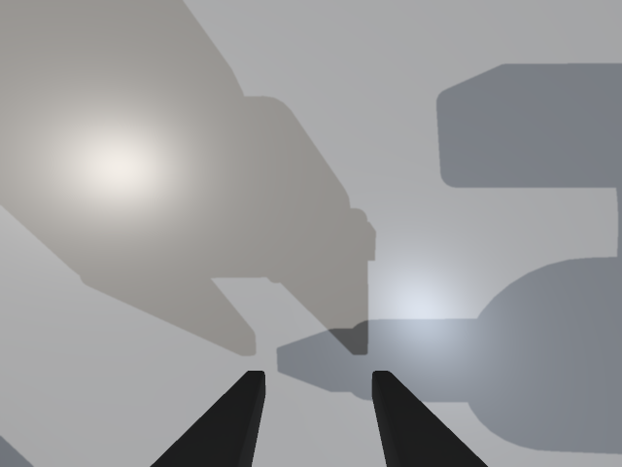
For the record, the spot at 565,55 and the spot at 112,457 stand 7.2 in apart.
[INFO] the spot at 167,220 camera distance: 3.7 in.
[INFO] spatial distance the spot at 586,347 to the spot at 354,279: 3 in.
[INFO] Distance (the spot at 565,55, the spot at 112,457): 7.2 in.
